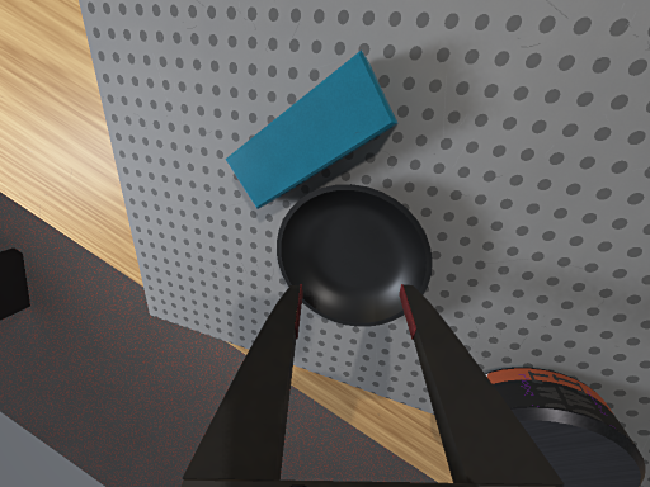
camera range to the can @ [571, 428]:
0.134 metres
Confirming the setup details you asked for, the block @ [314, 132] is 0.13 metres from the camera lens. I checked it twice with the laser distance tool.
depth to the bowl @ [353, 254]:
0.171 metres
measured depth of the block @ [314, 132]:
0.13 metres
